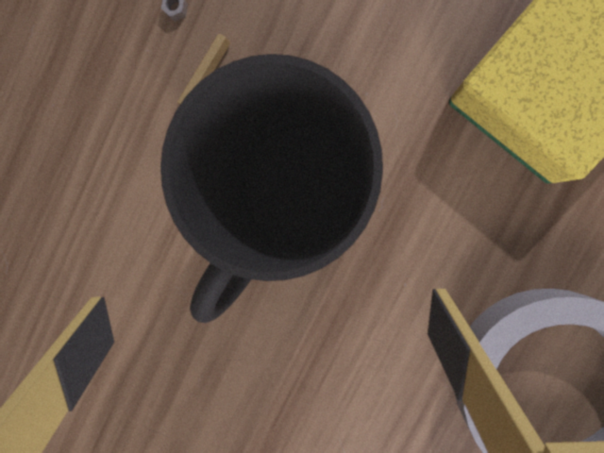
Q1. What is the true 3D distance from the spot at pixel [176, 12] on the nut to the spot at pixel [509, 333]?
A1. Around 256 millimeters, point to point.

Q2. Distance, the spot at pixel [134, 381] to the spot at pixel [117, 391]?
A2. My estimate is 13 millimeters.

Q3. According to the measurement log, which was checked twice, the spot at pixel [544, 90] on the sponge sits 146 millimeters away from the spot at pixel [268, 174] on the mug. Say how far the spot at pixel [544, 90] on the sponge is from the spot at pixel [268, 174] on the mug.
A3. I'll go with the given 146 millimeters.

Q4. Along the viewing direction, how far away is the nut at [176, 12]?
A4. 249 millimeters from the camera.

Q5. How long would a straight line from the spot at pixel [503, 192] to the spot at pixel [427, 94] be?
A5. It comes to 69 millimeters.

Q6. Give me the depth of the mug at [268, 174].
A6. The depth is 248 millimeters.

